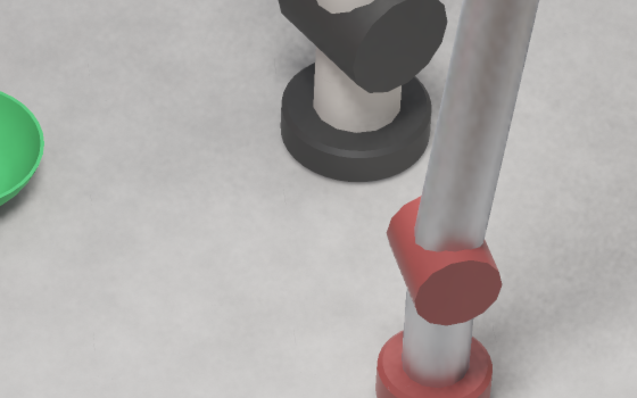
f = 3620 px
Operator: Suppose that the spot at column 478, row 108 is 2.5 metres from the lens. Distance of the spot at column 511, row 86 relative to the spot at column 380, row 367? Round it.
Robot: about 0.3 metres
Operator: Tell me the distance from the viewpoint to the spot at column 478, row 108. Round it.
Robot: 2.5 metres
